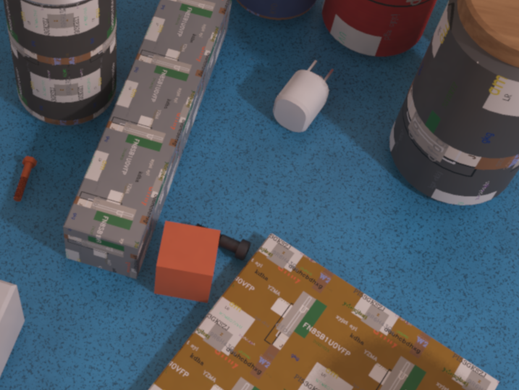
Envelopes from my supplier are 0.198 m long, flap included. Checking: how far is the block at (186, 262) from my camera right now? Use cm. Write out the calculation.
Actual size ≈ 3.2 cm
Edge pixels: (158, 256), (213, 266)
Size in the image = √((213 − 158)² + (266 − 256)²) = 56 px
Focal length ≈ 900 px
Depth = focal length × actual size / size in the image = 900 × 3.2 / 56 = 51.4 cm
